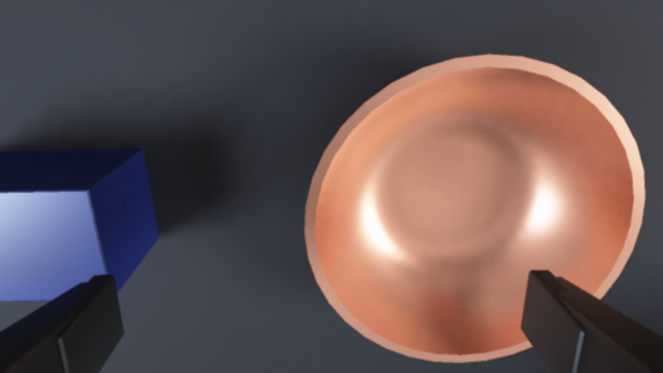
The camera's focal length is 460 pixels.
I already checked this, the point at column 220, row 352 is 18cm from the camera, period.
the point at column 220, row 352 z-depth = 18cm
